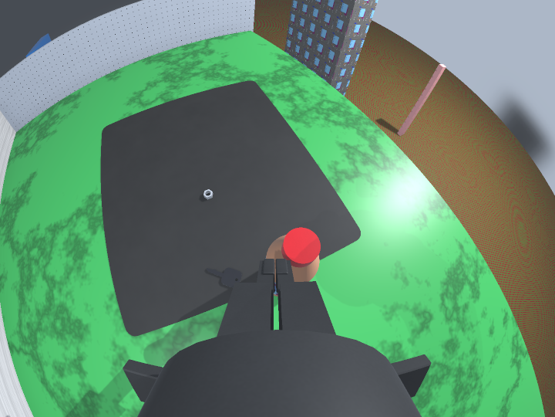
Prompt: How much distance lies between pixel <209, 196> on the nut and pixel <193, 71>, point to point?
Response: 40.4 cm

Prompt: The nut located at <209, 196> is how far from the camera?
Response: 34.3 cm

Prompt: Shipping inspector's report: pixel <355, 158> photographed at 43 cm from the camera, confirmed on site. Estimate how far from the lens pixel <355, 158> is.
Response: 43 cm

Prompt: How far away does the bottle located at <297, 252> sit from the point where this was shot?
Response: 18.1 cm

